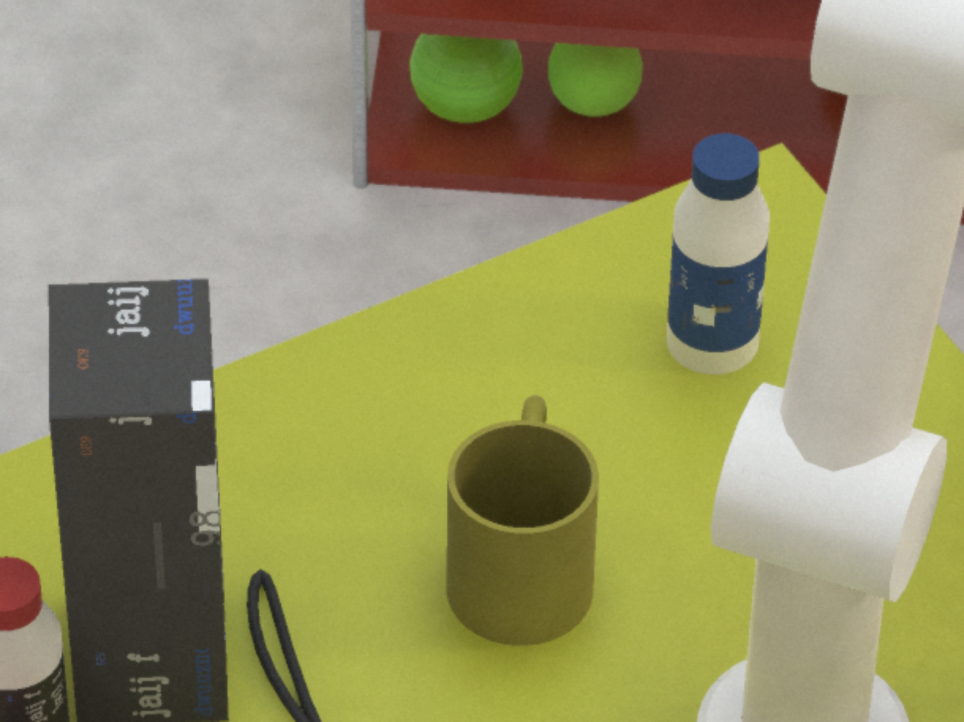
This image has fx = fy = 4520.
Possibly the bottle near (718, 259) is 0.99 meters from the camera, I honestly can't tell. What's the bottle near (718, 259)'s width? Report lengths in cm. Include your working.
Distance ≈ 205.8 cm
Endpoints: (673, 250), (766, 257)
Apparent span = √((766 - 673)² + (257 - 250)²) = 93 px
Actual span = distance × apparent span / focal length = 205.8 × 93 / 4520 = 4.2 cm
